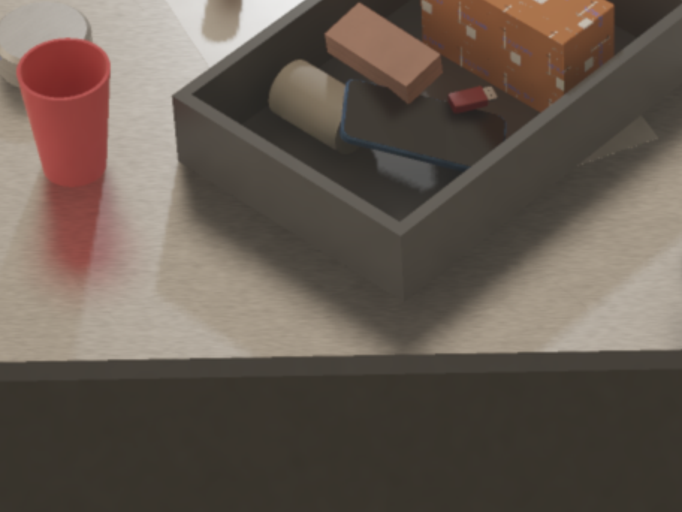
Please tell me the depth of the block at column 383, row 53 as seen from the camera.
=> Roughly 3.9 m.
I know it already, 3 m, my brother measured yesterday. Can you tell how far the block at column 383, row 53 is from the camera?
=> 3 m.
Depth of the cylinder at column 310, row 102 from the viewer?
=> Roughly 3 m.
